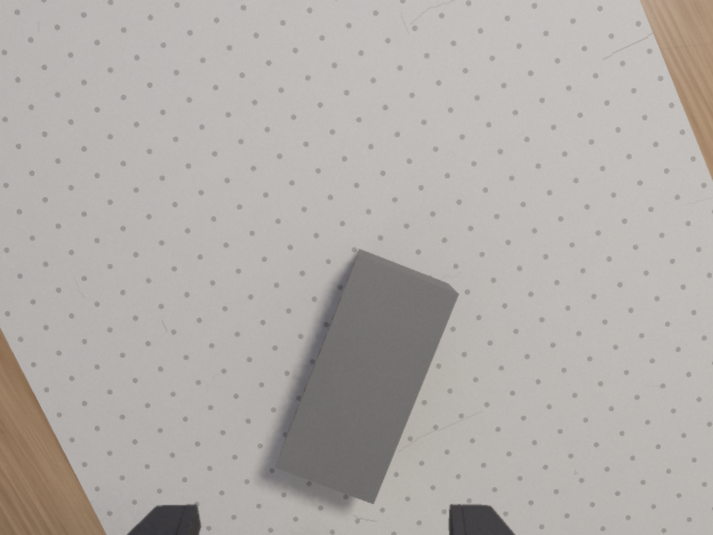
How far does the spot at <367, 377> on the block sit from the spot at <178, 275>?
7.3 centimetres.
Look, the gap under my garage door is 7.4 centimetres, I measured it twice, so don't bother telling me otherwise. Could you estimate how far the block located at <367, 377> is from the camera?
20.4 centimetres.
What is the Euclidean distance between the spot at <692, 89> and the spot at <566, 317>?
8.4 centimetres.
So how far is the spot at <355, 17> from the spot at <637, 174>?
10.4 centimetres.
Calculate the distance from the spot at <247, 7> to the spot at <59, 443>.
15.6 centimetres.
